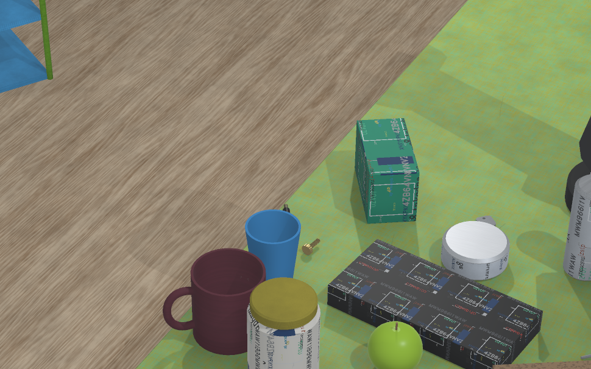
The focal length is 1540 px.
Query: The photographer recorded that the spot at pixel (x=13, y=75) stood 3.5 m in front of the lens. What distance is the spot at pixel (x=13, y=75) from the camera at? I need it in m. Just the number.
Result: 3.5
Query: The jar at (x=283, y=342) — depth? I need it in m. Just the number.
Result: 1.69
